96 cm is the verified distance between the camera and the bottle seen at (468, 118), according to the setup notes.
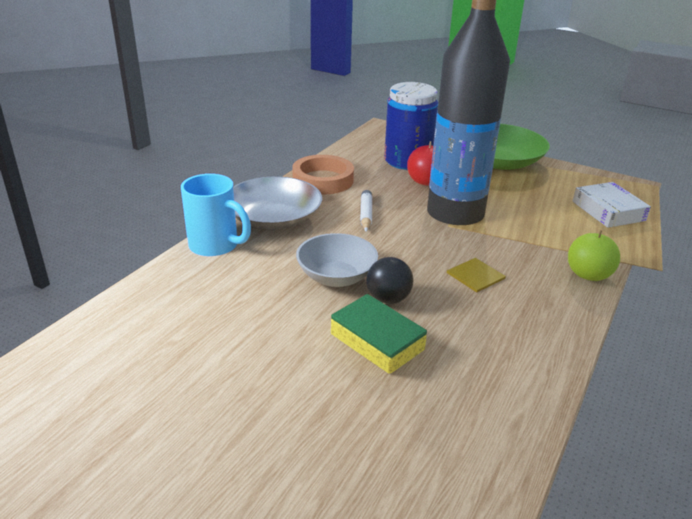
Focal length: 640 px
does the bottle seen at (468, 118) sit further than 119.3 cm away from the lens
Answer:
no
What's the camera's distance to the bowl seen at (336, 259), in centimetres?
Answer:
about 95.5 cm
